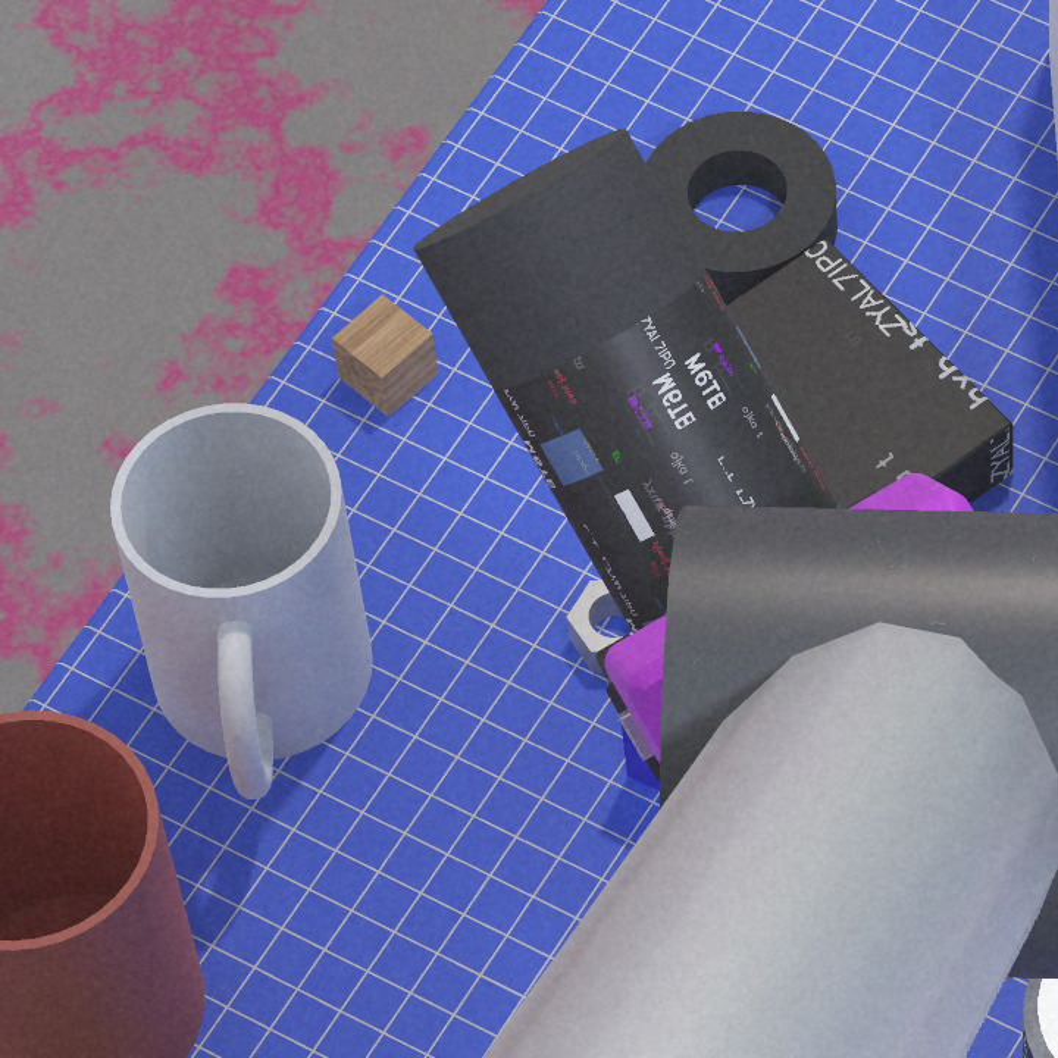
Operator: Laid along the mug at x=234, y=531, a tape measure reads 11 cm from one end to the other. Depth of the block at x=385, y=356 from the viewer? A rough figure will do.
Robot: 171 cm
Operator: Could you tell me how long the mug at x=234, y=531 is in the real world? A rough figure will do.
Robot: 11 cm
